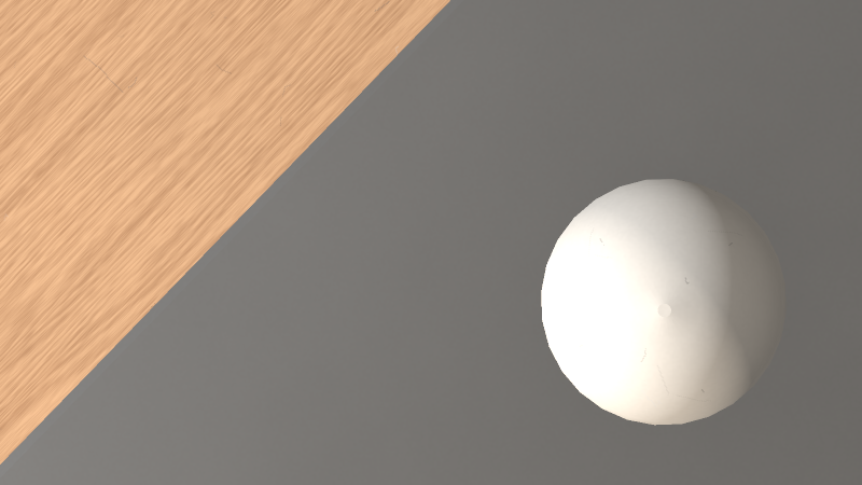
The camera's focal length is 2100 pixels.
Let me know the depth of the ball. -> 34.6 cm
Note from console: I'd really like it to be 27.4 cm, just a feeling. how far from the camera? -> 34.6 cm
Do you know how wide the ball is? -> 4.1 cm
